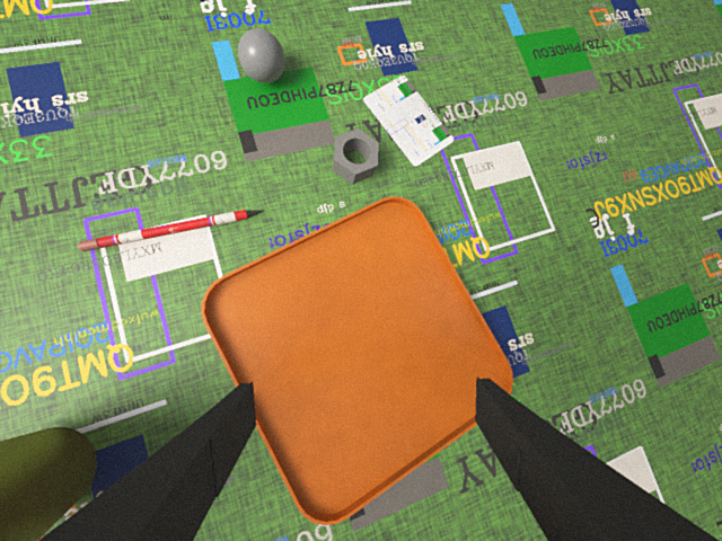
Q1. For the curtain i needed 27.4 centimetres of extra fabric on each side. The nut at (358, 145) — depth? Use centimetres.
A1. 28.3

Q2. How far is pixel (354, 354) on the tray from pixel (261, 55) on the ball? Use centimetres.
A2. 26.2

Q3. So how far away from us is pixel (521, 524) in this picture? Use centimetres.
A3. 25.9

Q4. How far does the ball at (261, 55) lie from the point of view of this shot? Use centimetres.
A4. 25.4

